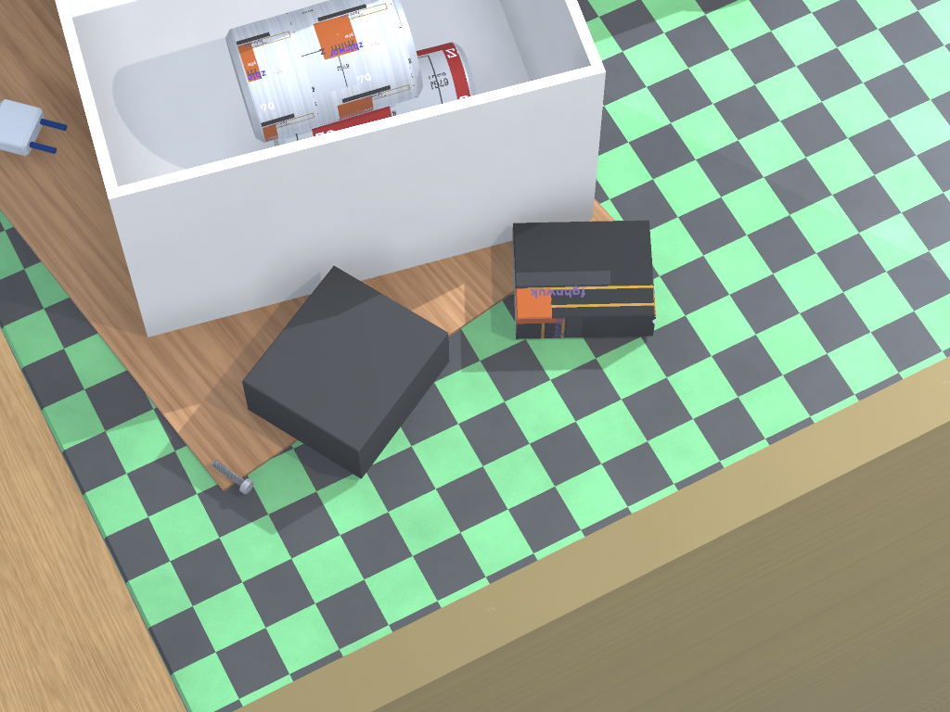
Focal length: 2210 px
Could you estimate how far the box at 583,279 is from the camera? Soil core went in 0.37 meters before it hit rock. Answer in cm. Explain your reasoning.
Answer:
Real size ≈ 8.8 cm
Edge pixels: (514, 281), (652, 278)
Size in pixels = √((652 − 514)² + (281 − 278)²) = 138 px
Distance from the camera = focal length × real size / size in pixels = 2210 × 8.8 / 138 = 140.9 cm
